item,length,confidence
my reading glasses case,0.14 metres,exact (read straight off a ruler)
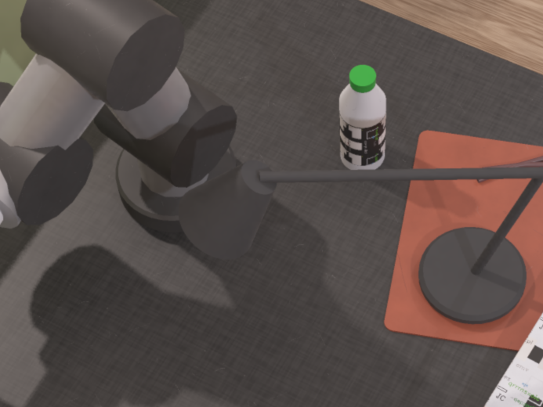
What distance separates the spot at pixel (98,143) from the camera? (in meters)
1.77m.
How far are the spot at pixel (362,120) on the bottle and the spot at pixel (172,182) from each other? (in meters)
That's roughly 0.23m.
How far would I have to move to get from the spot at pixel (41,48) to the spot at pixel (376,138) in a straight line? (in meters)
Estimated: 0.44m.
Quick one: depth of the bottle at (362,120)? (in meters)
The depth is 1.64m.
